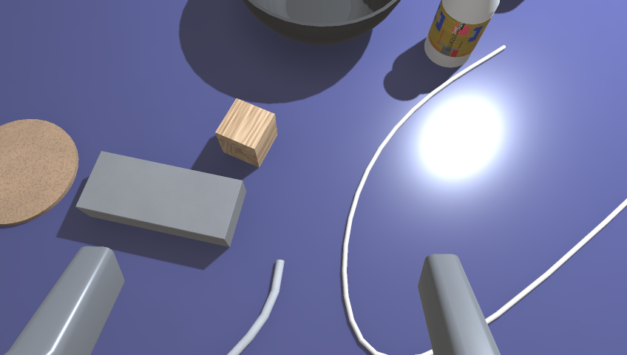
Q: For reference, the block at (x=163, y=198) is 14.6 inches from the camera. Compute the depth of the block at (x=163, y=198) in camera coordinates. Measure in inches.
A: 14.6 inches
